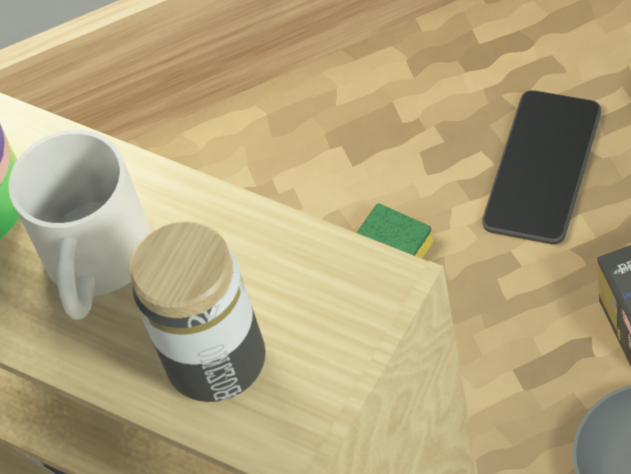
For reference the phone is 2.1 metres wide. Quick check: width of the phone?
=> I think there's been a mix-up: it looks like 0.07 metres, not 2.1 metres.
